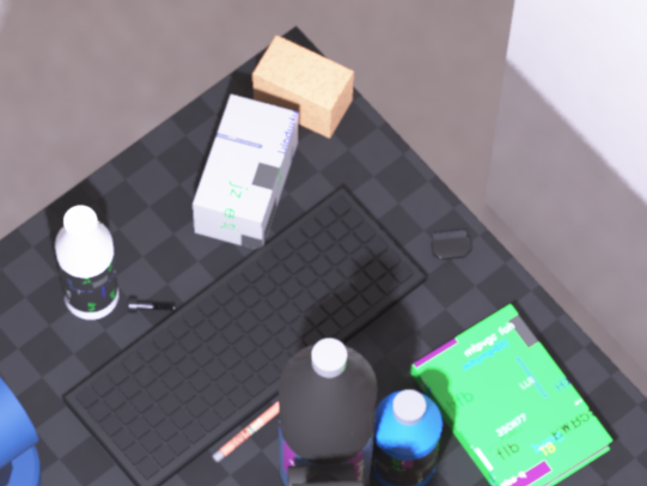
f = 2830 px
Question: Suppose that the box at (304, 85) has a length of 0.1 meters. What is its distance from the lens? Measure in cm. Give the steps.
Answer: Actual span = 10.0 cm (as stated)
Edges: (258, 65), (347, 107)
Span in the image = sqrt((347 - 258)^2 + (107 - 65)^2) = 98 px
Depth = focal length * actual span / span in the image = 2830 * 10.0 / 98 = 288.8 cm
